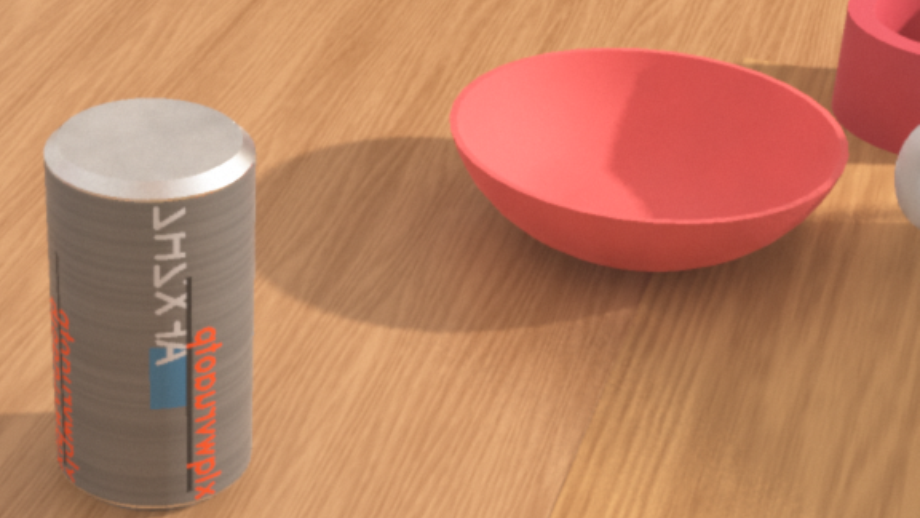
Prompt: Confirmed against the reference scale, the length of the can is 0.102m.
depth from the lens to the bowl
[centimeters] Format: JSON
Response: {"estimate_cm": 70.8}

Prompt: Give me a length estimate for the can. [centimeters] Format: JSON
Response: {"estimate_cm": 10.2}

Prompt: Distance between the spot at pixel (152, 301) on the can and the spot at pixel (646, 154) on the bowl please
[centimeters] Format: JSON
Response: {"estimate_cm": 25.1}

